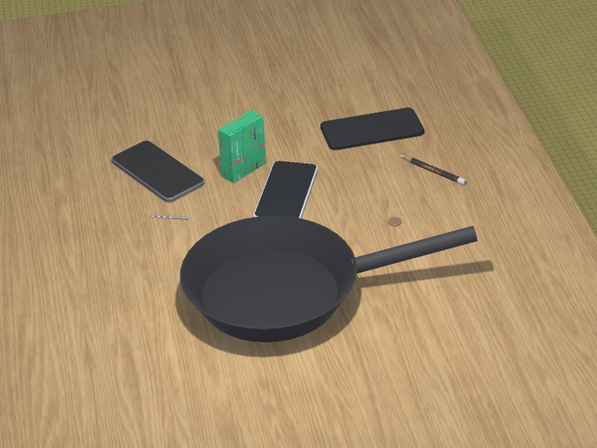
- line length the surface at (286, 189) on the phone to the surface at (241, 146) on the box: 0.09m
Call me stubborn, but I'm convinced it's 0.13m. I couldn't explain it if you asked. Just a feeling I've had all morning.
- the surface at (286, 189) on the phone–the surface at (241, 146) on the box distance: 0.09m
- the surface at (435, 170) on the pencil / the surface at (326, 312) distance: 0.4m
